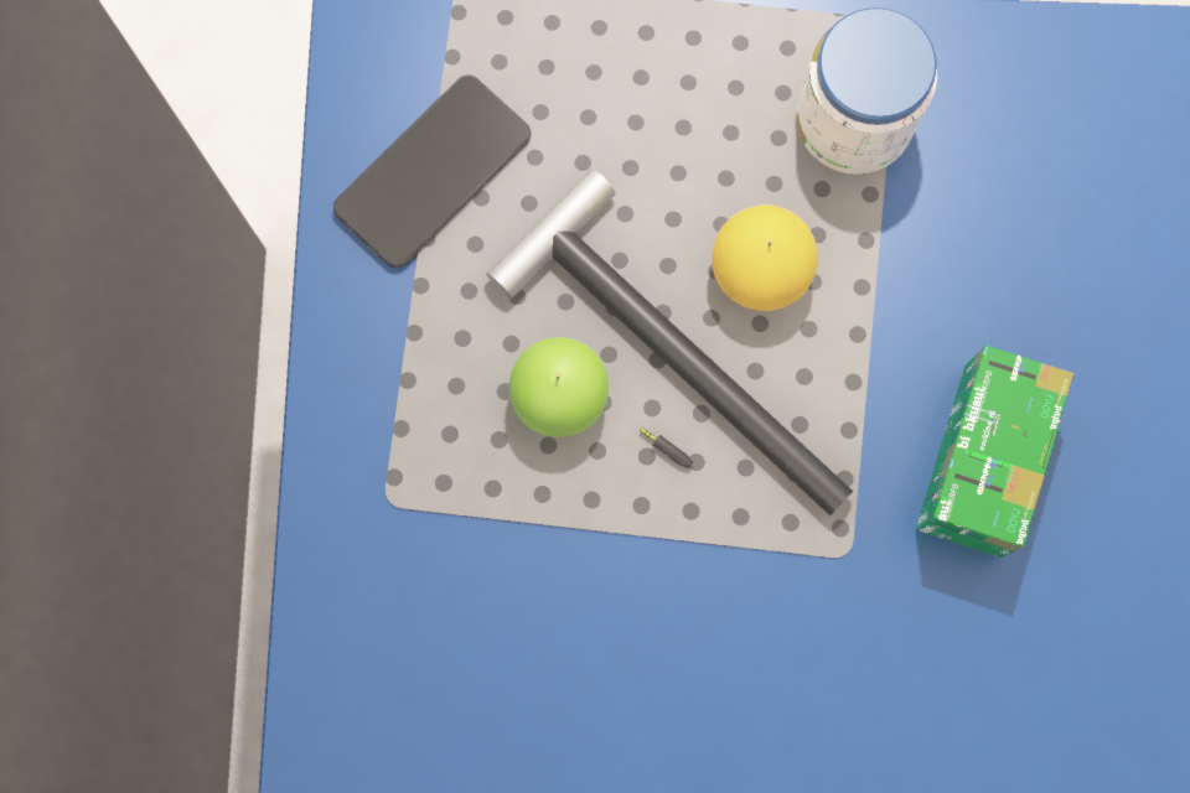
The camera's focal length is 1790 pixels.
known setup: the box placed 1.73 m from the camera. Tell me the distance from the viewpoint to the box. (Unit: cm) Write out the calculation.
Depth ≈ 173.0 cm (from the question)
Answer: 173.0 cm
